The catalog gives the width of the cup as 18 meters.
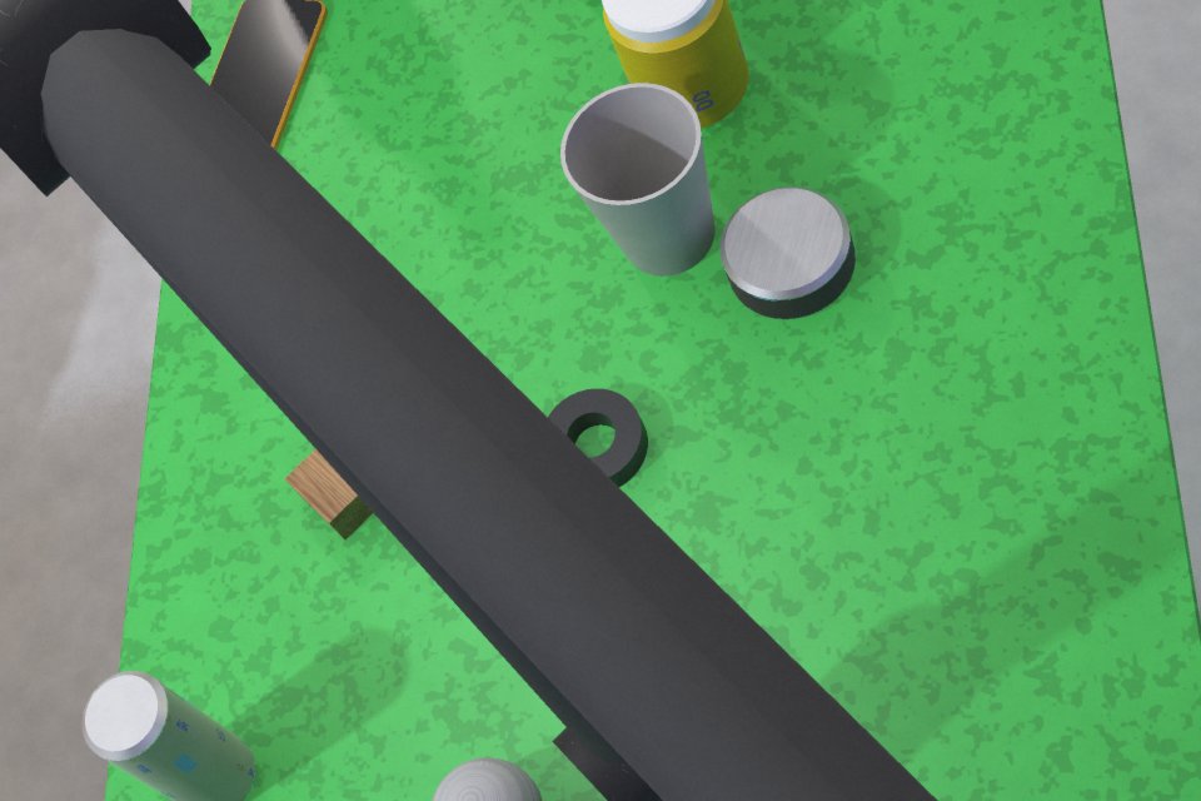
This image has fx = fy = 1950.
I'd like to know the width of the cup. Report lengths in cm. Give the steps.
18 meters can't be right, so I'll go by the picture.
Distance from the camera ≈ 123.7 cm
Opposite edges: (576, 190), (706, 171)
Apparent size = sqrt((706 - 576)^2 + (190 - 171)^2) = 131 px
Actual size = distance from the camera * apparent size / focal length = 123.7 * 131 / 1950 = 8.3 cm
